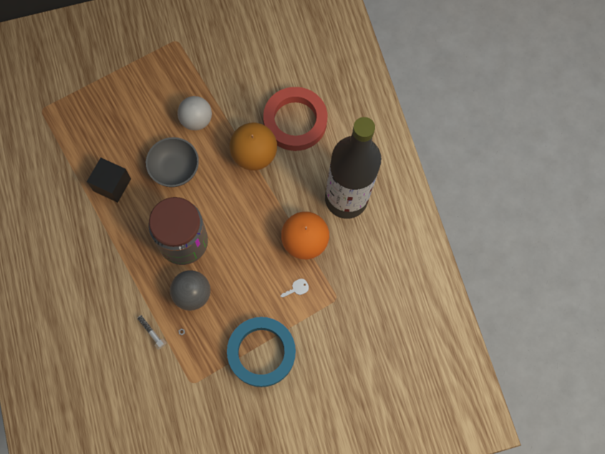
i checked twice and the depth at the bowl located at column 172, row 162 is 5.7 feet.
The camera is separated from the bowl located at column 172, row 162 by 5.7 feet.
